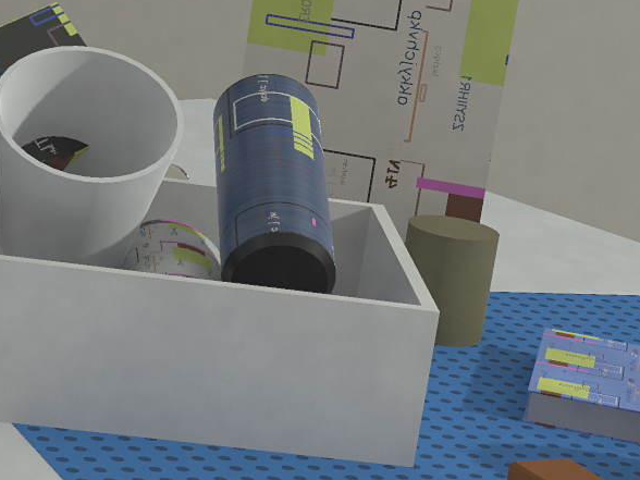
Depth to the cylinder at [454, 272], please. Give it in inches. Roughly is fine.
53
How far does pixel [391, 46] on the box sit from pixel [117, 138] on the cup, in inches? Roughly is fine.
10
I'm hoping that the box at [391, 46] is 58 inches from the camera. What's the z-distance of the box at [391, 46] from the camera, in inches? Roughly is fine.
55
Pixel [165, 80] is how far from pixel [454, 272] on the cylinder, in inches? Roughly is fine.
147
